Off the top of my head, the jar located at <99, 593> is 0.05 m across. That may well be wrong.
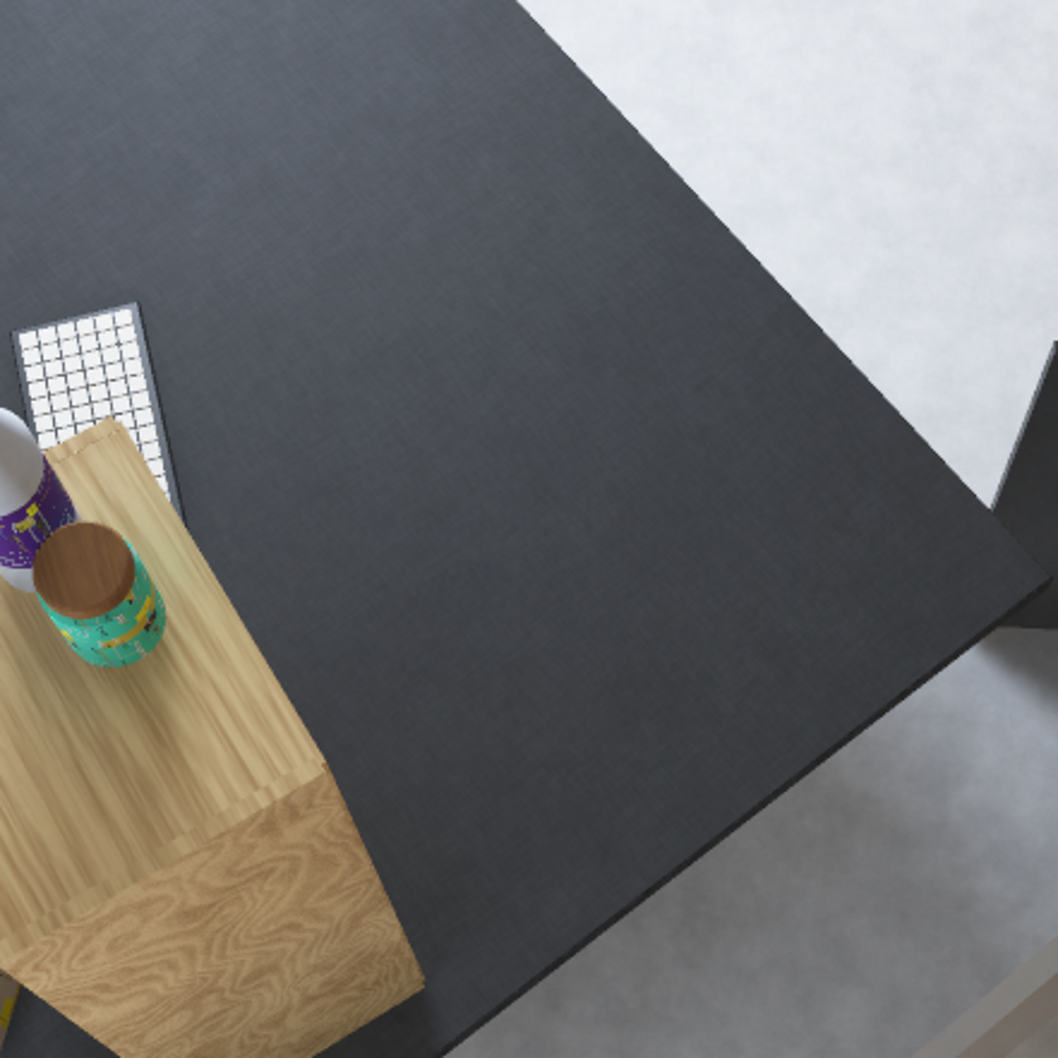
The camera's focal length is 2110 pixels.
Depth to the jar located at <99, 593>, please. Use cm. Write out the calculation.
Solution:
True size ≈ 6.1 cm
Endpoints: (55, 625), (139, 565)
Size in the image = √((139 - 55)² + (625 - 565)²) = 103 px
Distance from the camera = focal length × true size / size in the image = 2110 × 6.1 / 103 = 125.0 cm
